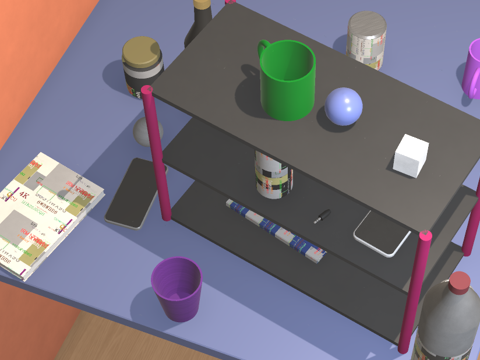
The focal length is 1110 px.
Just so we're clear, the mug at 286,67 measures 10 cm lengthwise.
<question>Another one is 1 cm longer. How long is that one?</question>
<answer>11 cm</answer>
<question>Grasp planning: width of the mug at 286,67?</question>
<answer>7 cm</answer>
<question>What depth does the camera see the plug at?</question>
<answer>148 cm</answer>
